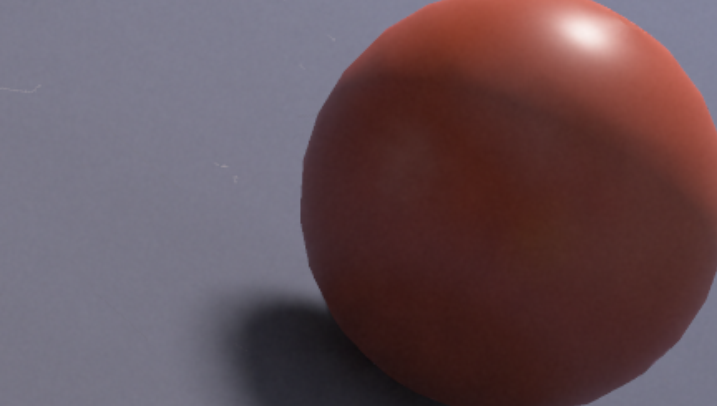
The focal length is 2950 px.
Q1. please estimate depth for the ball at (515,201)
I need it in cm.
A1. 36.2 cm

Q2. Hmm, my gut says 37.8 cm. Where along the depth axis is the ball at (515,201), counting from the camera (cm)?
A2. 36.2 cm

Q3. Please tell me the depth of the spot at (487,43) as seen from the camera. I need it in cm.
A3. 37 cm

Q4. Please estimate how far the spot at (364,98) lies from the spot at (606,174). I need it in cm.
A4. 3.3 cm

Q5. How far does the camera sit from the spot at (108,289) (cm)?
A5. 36.7 cm

